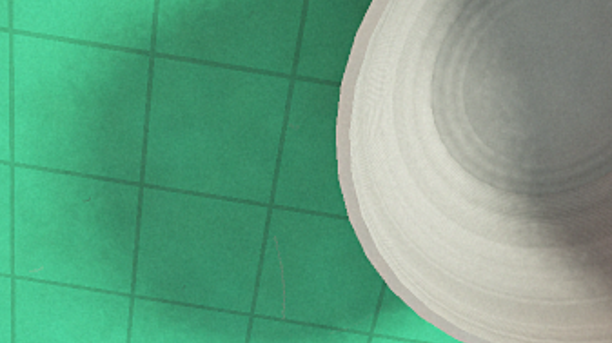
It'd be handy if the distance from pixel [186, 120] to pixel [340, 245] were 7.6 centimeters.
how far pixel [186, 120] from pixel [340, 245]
6.2 centimeters
